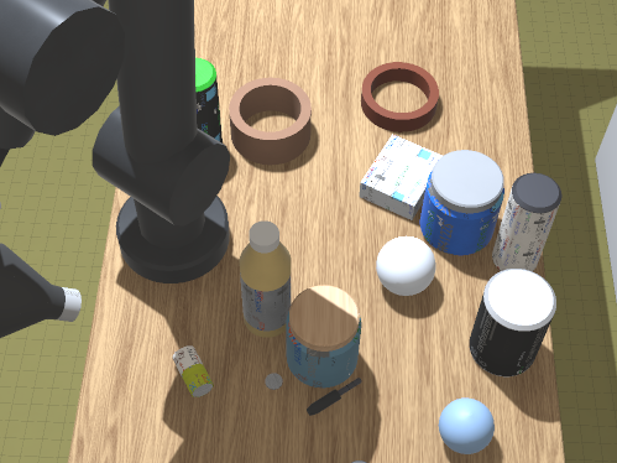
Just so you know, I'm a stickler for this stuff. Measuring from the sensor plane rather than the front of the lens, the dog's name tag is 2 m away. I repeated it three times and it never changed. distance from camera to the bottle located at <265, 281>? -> 1.031 m
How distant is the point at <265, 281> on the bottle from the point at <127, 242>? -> 0.206 m
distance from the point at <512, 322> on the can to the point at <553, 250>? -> 1.163 m
